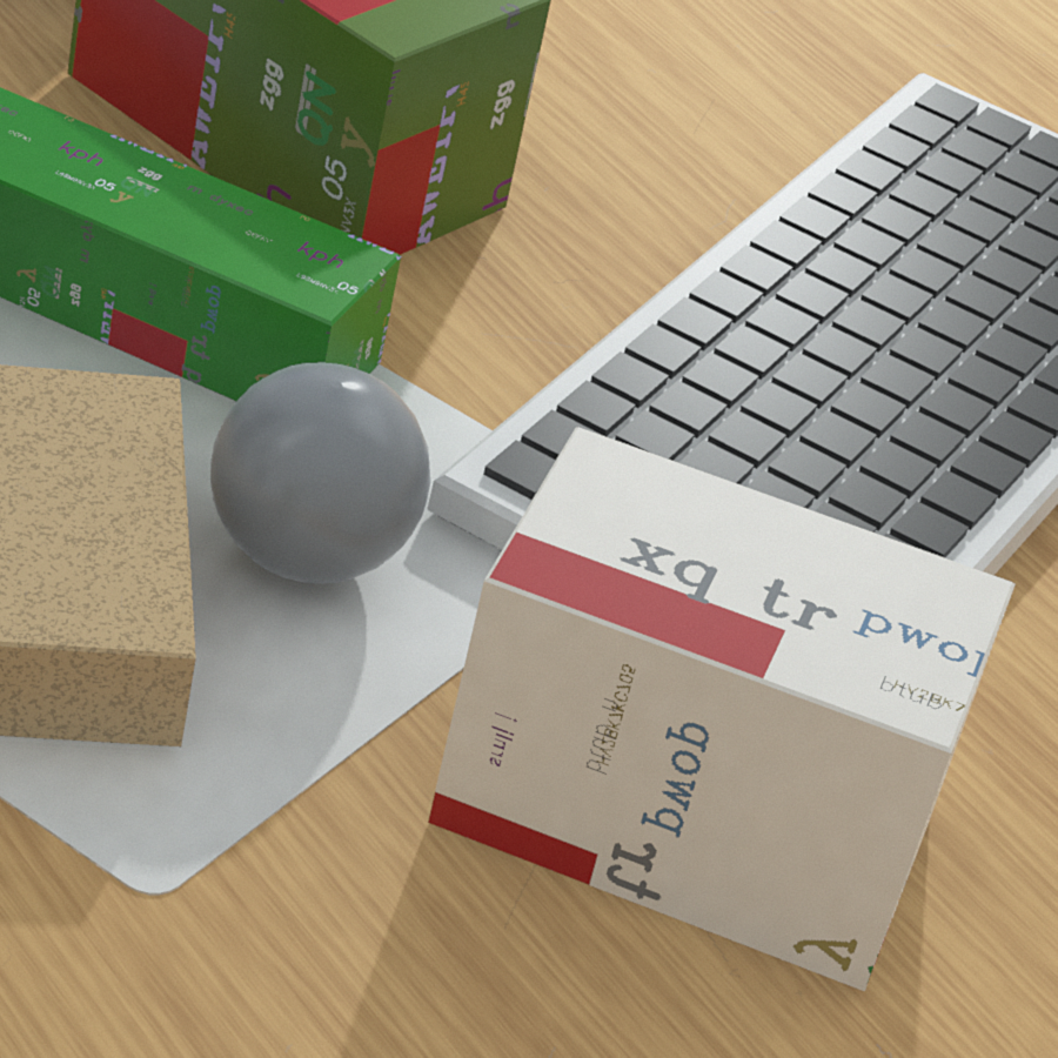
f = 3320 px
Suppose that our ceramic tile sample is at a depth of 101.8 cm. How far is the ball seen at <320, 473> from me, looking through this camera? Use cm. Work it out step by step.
Actual size ≈ 5.5 cm
Opposite edges: (211, 473), (429, 473)
Apparent size = 429 - 211 = 218 px
Depth = focal length × actual size / apparent size = 3320 × 5.5 / 218 = 83.8 cm
